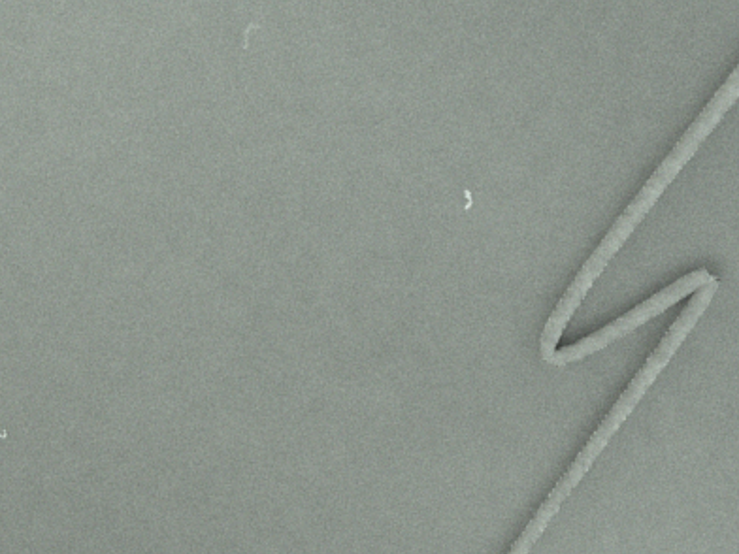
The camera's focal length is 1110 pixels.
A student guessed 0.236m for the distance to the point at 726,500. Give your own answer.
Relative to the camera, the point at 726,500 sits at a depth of 0.202m.
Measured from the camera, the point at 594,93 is 0.183m away.
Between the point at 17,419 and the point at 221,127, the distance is 0.087m.
